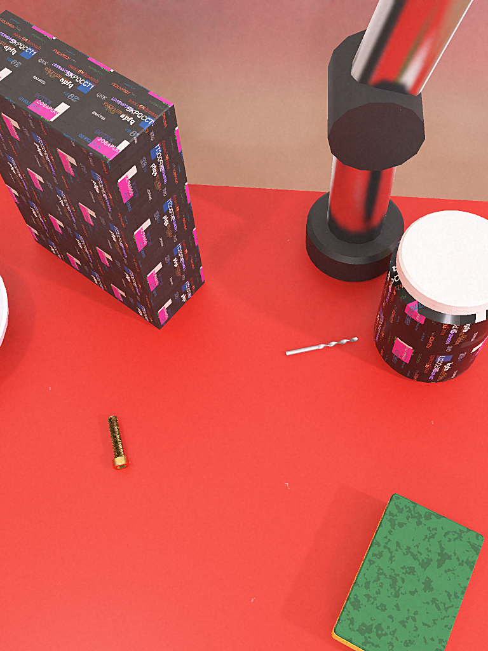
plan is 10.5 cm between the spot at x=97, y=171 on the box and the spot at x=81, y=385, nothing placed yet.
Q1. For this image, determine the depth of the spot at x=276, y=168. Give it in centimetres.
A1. 78.3 cm

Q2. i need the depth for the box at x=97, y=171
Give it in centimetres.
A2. 41.8 cm

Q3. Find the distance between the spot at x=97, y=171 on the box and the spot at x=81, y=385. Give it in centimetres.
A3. 20.3 cm

